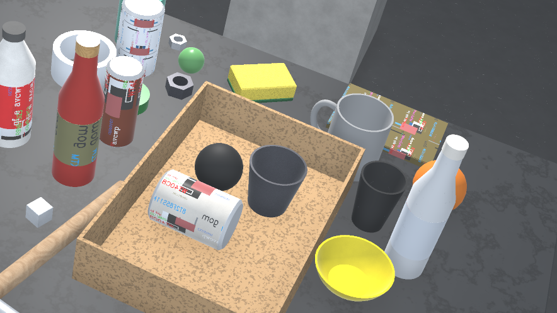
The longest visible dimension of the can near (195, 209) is 12 cm.
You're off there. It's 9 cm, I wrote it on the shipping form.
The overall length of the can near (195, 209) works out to 9 cm.
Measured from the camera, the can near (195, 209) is 98 cm away.
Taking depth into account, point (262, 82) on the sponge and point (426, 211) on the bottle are 31 cm apart.
